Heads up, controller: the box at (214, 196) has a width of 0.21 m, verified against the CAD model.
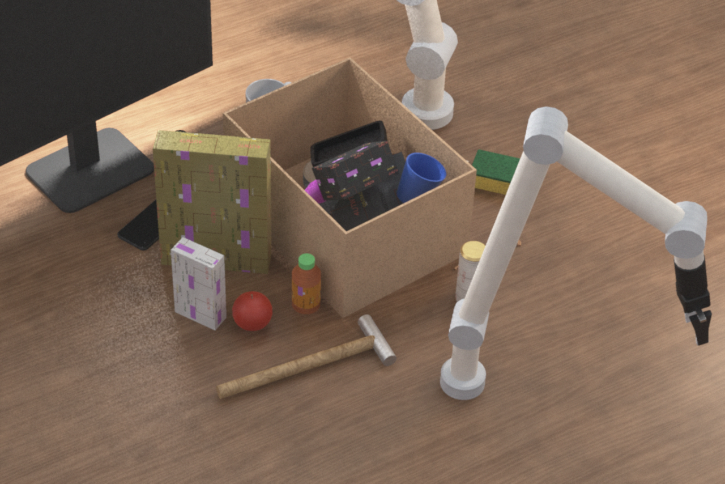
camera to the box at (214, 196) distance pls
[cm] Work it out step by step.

Physical size ≈ 21.0 cm, as given
Edge pixels: (156, 201), (270, 201)
Size in the image = 270 - 156 = 114 px
Focal length ≈ 1740 px
Distance from the camera = focal length * physical size / size in the image = 1740 * 21.0 / 114 = 320.5 cm
